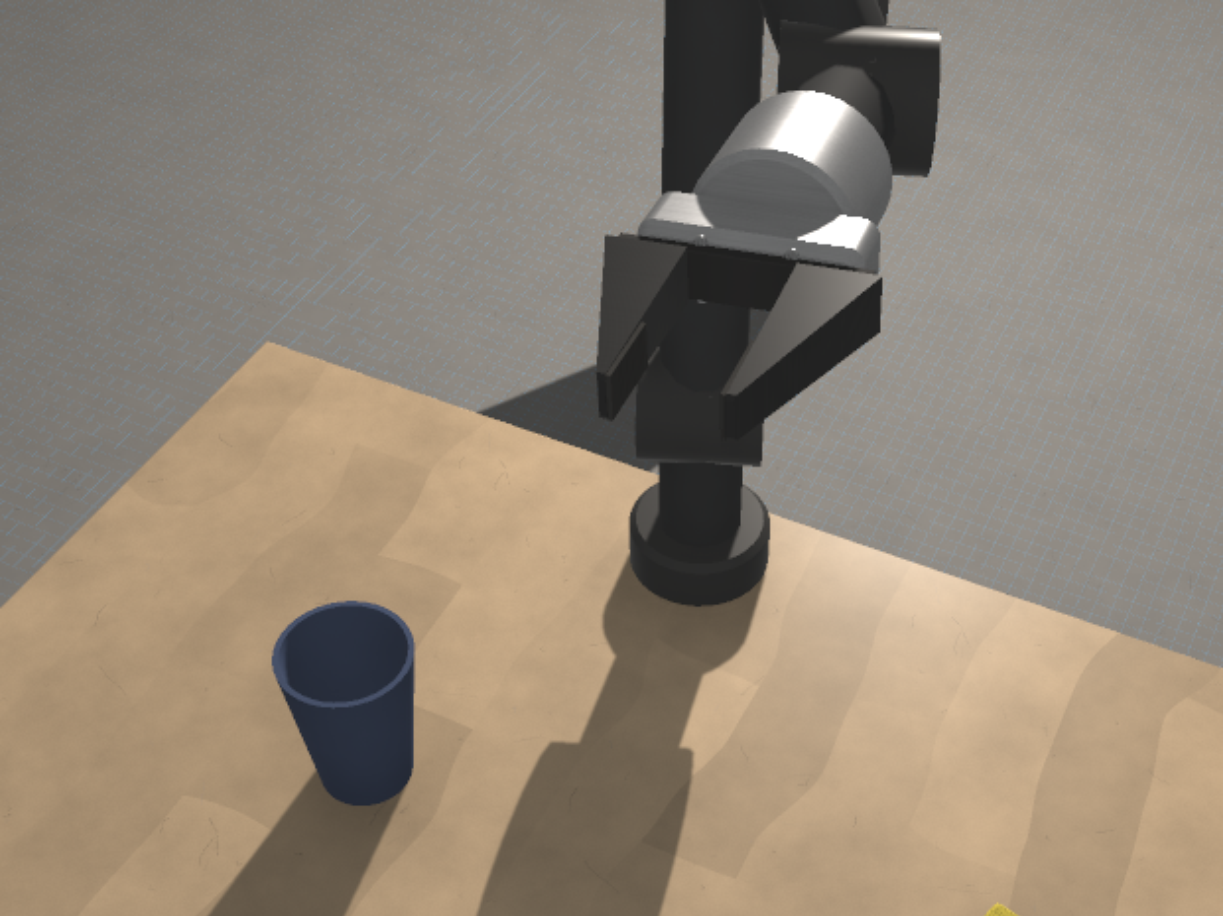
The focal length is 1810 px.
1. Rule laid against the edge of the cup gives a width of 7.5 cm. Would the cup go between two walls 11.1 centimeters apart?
Yes.
